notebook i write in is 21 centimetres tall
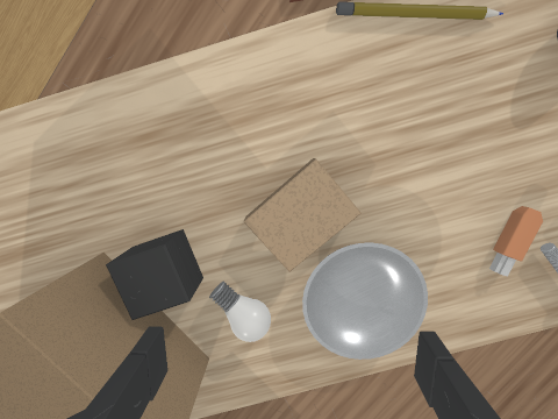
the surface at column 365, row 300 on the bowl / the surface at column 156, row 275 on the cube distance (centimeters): 16
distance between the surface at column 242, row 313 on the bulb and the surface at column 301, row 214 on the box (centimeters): 9
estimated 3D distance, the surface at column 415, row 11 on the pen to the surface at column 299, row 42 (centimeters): 8
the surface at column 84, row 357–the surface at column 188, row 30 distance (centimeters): 22
